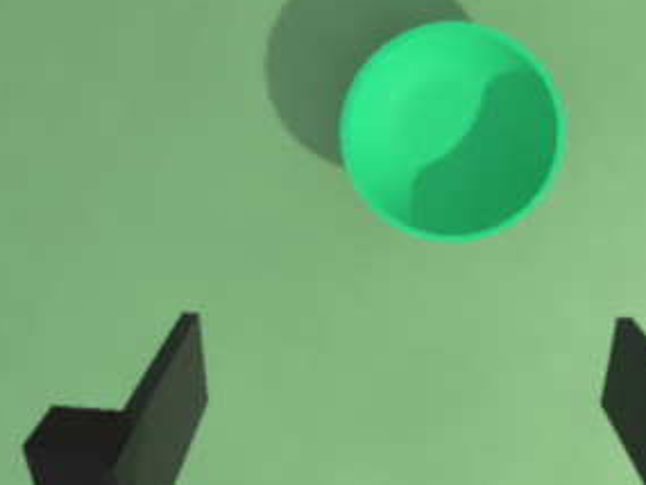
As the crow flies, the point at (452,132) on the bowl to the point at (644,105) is 9 centimeters.
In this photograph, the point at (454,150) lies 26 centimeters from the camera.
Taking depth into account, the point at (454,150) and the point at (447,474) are 17 centimeters apart.
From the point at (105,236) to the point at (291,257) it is 9 centimeters.
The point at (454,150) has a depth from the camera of 26 centimeters.
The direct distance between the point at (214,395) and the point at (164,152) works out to 12 centimeters.
